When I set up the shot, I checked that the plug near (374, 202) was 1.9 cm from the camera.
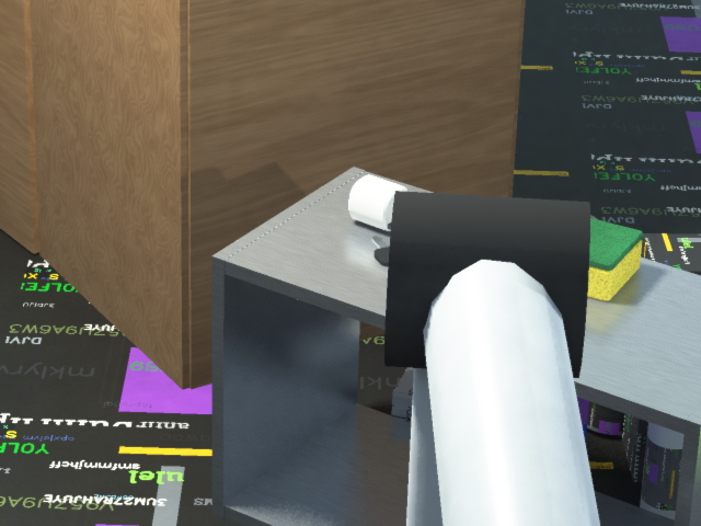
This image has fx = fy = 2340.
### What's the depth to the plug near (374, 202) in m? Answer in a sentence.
That 1.9 cm doesn't fit this picture. I'd estimate 1.9 m.

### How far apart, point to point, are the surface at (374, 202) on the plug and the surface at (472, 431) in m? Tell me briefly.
0.7 m

